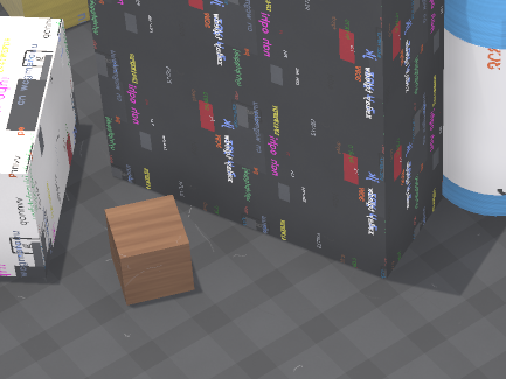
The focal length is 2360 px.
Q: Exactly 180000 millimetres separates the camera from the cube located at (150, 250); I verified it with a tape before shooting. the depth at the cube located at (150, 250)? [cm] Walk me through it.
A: 180000 millimetres can't be right, so I'll go by the picture.
True span ~ 3.5 cm
Edge pixels: (113, 257), (187, 241)
Span in pixels = sqrt((187 - 113)**2 + (257 - 241)**2) = 76 px
Distance = focal length * true span / span in pixels = 2360 * 3.5 / 76 = 108.7 cm
